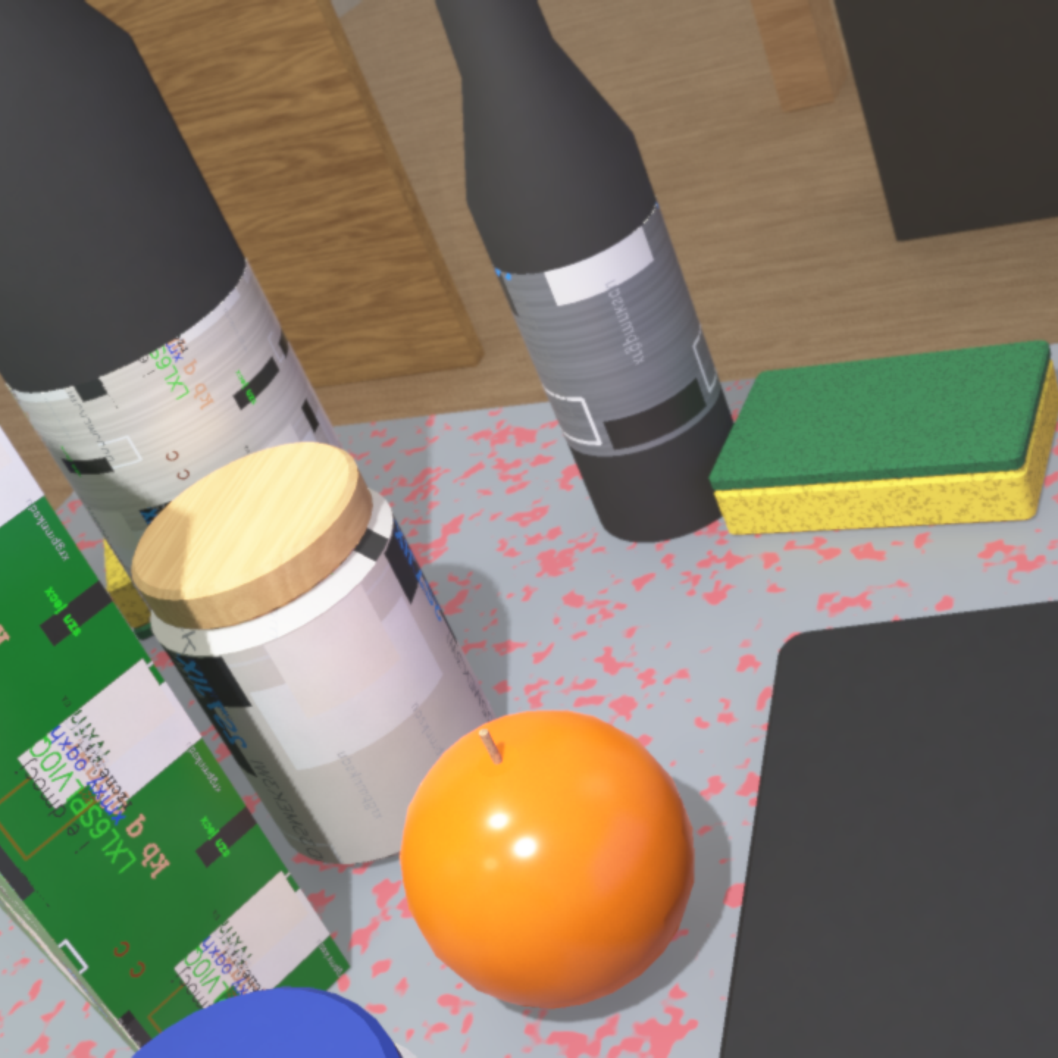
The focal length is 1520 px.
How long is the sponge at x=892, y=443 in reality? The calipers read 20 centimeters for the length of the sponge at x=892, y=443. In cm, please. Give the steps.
Physical size = 20.0 cm (from the question)
Answer: 20.0 cm
